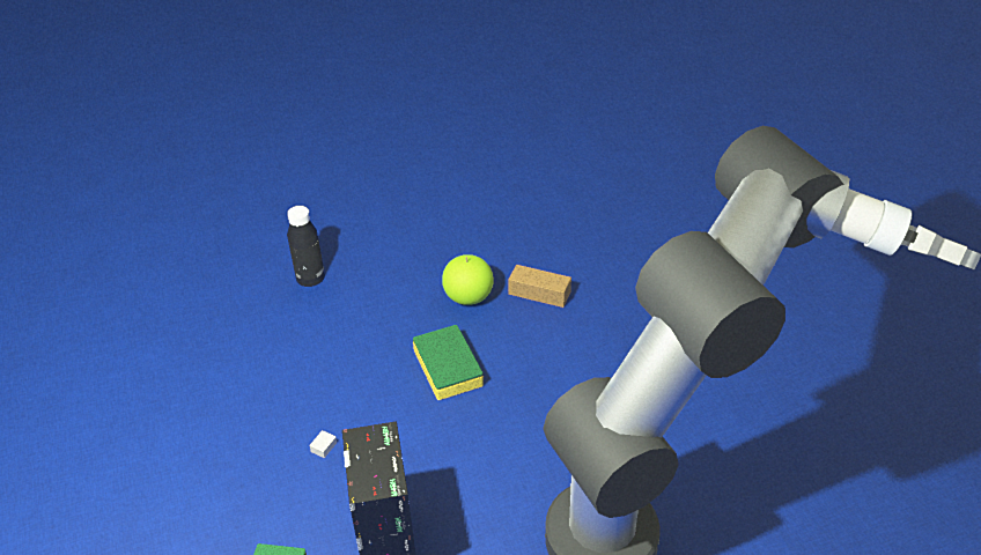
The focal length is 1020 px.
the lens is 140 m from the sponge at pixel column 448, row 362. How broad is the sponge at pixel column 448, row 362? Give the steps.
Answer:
140 m can't be right, so I'll go by the picture.
Distance from the camera ≈ 140.4 cm
Opposite edges: (424, 372), (470, 351)
Size in pixels = sqrt((470 - 424)^2 + (372 - 351)^2) = 51 px
Physical size = distance from the camera * size in pixels / focal length = 140.4 * 51 / 1020 = 7.0 cm
